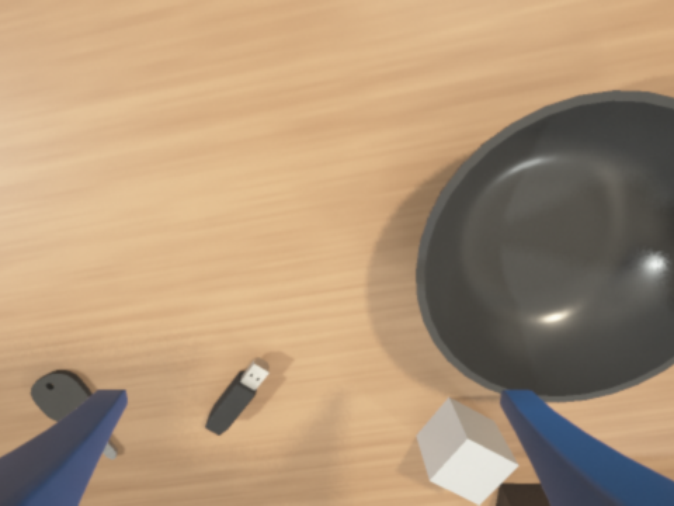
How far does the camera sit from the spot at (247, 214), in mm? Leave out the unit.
179
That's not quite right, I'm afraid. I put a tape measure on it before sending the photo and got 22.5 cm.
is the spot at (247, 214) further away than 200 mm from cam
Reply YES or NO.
YES.
